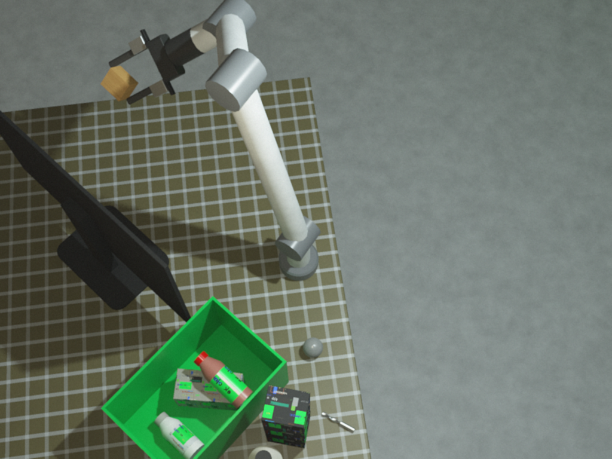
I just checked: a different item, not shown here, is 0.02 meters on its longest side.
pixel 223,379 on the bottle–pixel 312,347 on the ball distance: 0.22 meters
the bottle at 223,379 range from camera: 1.58 meters
